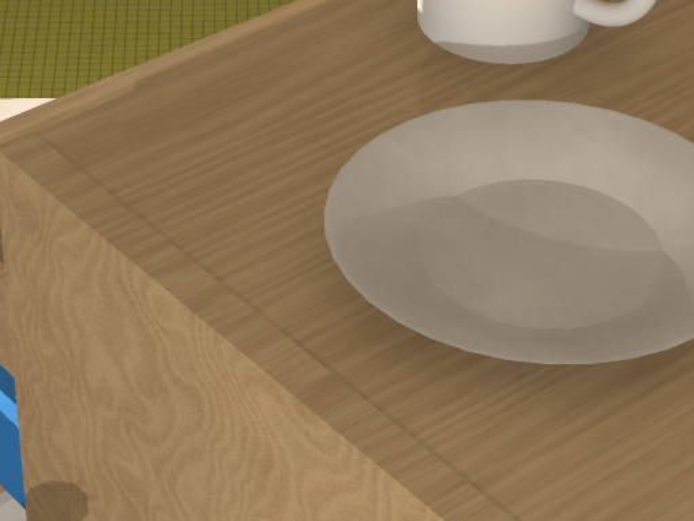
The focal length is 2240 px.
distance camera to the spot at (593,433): 76 centimeters
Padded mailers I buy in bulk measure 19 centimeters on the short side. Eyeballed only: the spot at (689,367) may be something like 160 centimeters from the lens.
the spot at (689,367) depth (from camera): 79 centimeters
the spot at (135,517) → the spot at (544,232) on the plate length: 21 centimeters
